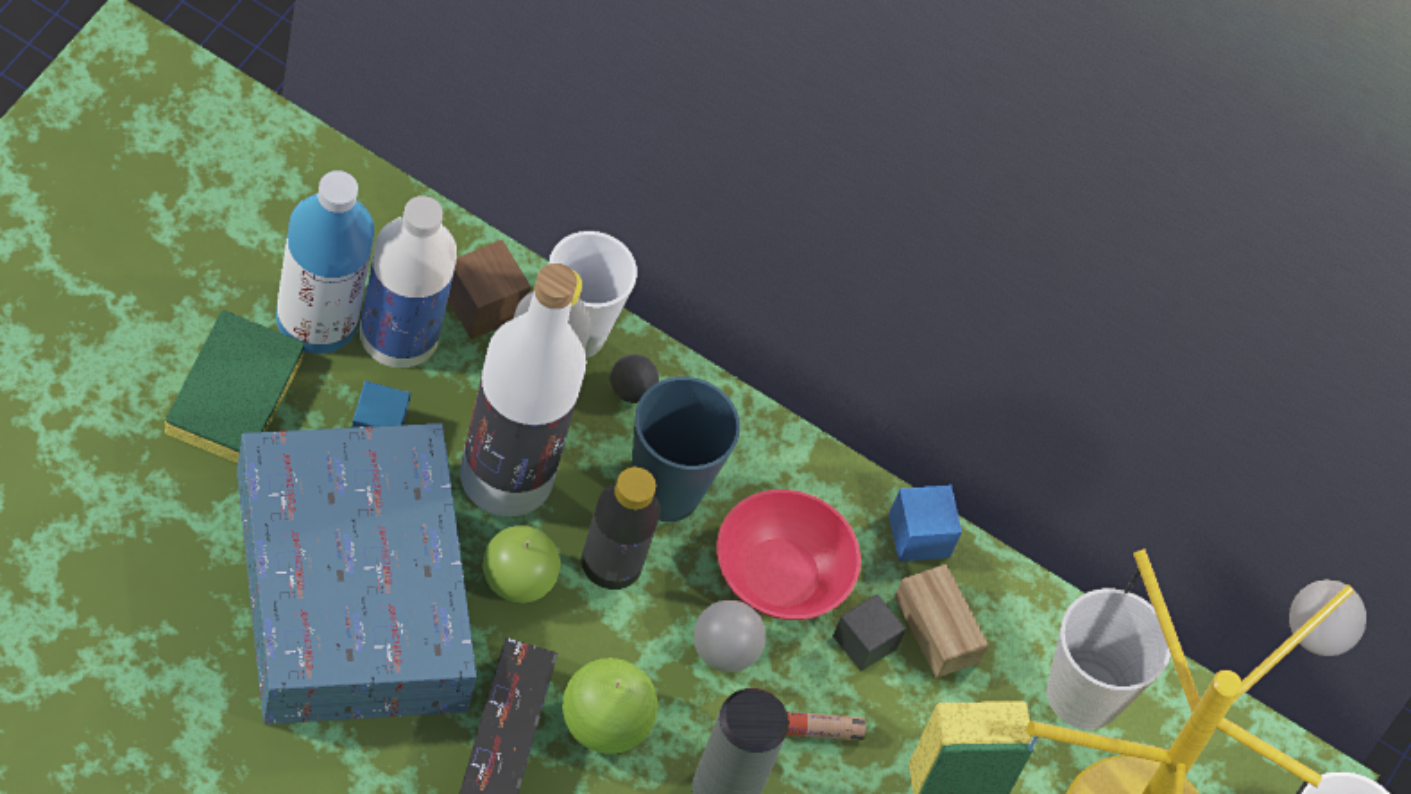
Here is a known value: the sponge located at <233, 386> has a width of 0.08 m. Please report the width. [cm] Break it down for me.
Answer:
Physical size ≈ 8.0 cm (given)
Answer: 8.0 cm
